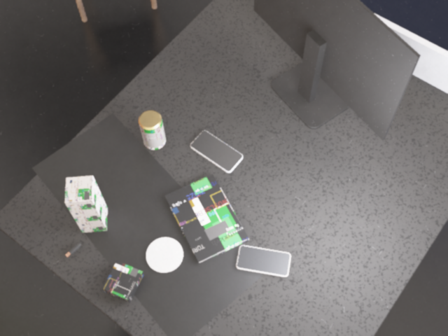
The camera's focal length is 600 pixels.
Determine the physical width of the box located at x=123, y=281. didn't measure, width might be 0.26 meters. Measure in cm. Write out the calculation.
Distance from the camera ≈ 157.5 cm
Edge pixels: (109, 274), (136, 288)
Size in pixels = √((136 - 109)² + (288 - 274)²) = 30 px
Actual size = distance from the camera · size in pixels / focal length = 157.5 · 30 / 600 = 7.9 cm
